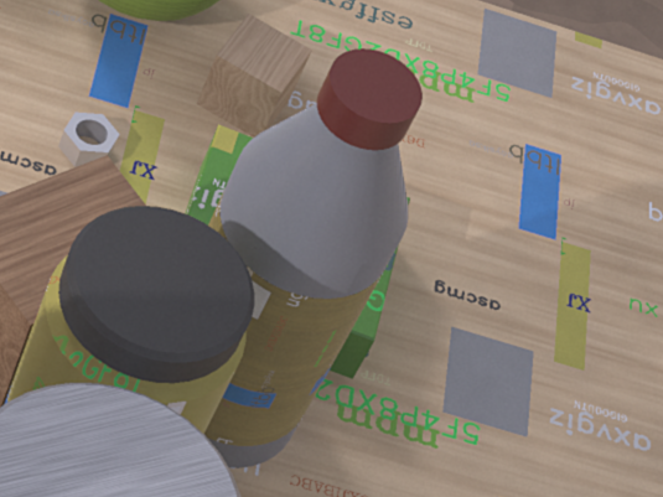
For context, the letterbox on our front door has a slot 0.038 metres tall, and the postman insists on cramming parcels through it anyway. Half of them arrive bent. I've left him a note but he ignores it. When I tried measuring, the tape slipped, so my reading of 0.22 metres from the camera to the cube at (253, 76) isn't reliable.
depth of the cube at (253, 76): 0.872 metres
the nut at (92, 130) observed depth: 0.862 metres
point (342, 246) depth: 0.698 metres
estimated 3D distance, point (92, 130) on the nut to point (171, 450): 0.283 metres
